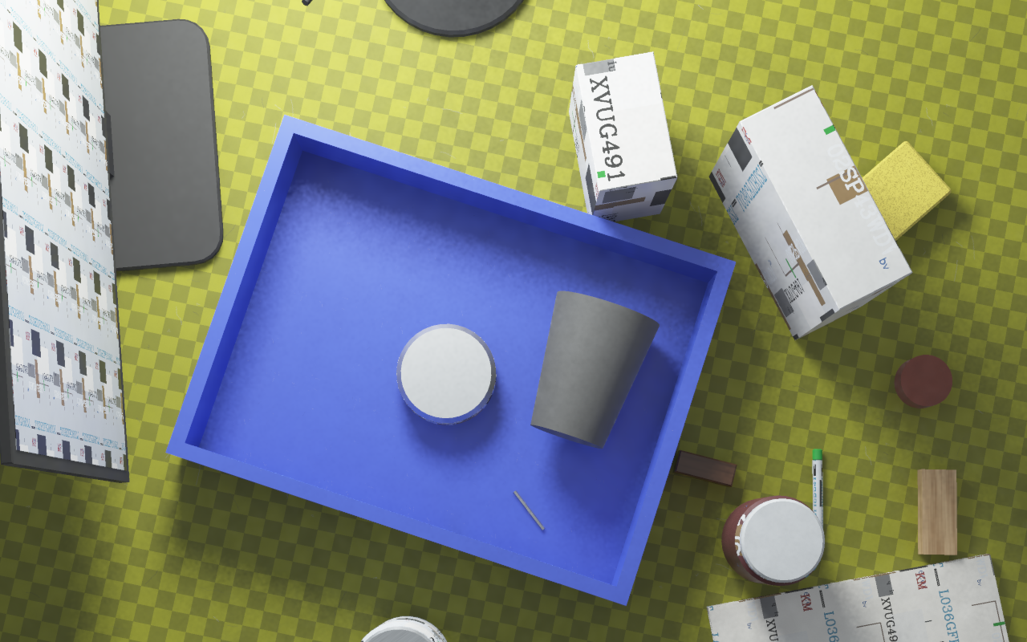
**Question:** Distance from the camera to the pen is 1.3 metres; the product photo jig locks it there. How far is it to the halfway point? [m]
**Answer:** That comes to 0.65 metres.

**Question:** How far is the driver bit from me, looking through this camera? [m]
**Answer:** It's 1.3 metres away.

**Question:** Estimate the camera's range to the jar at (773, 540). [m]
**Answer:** It's 1.21 metres away.

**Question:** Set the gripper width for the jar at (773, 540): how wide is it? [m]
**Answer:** 0.06 metres

